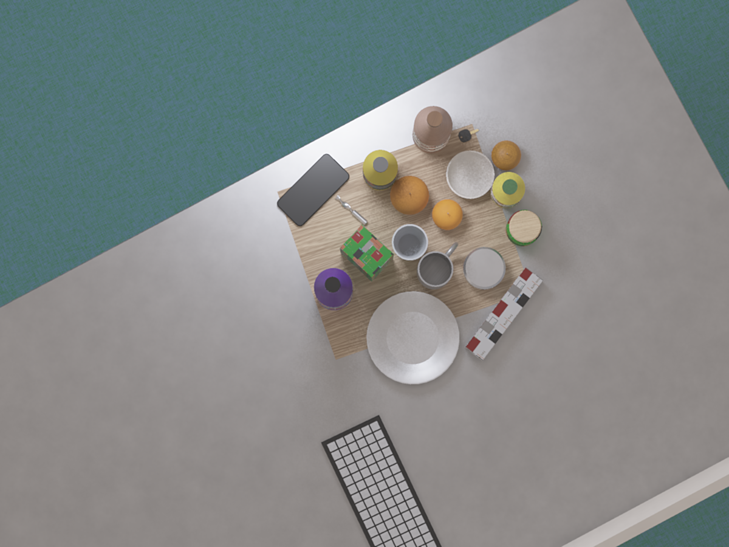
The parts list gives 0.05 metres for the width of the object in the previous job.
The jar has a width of 0.07 metres.
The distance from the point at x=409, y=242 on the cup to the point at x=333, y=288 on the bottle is 0.35 metres.
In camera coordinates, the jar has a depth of 5.39 metres.
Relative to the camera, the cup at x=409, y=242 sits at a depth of 5.48 metres.
